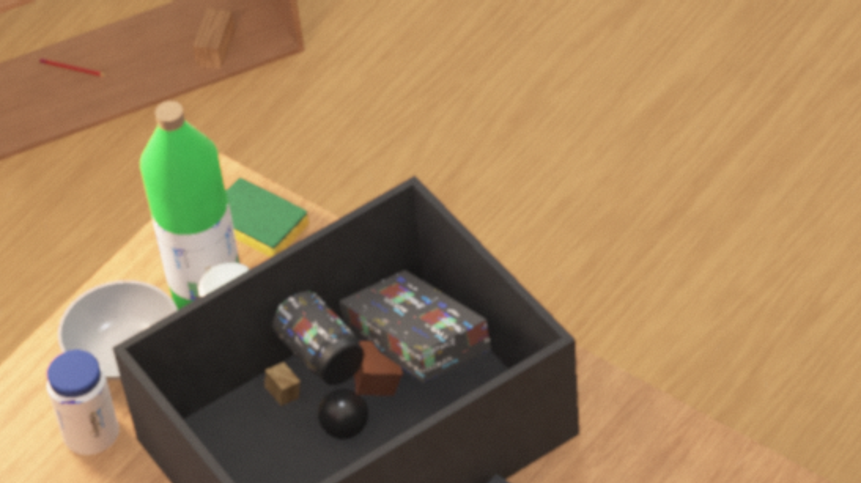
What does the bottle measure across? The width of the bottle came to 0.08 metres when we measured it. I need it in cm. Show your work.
Real span ~ 8.0 cm (from the question)
There's nothing to calculate: the width is 8.0 cm.
